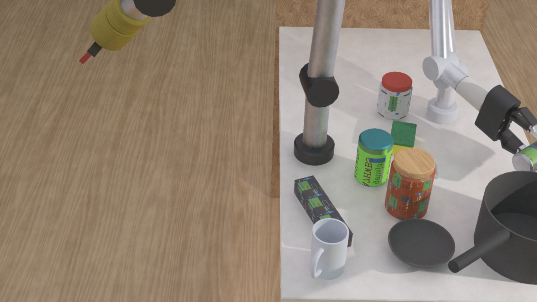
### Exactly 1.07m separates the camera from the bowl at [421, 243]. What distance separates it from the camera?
The distance from the camera to the bowl at [421, 243] is 1.07m.

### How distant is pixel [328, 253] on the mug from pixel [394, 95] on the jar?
The 3D distance between pixel [394, 95] on the jar and pixel [328, 253] on the mug comes to 0.4m.

